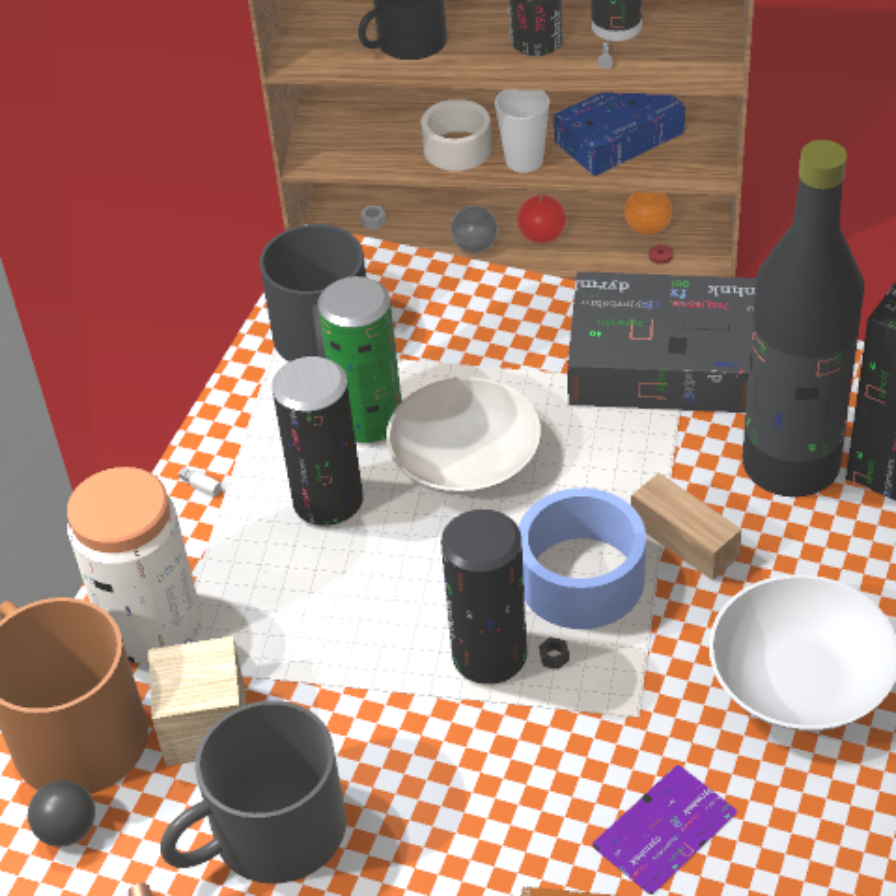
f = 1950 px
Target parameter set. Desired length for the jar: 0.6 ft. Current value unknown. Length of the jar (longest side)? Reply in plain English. around 0.4 ft
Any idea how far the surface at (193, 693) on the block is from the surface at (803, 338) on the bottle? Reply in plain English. Straight line: 1.6 ft.
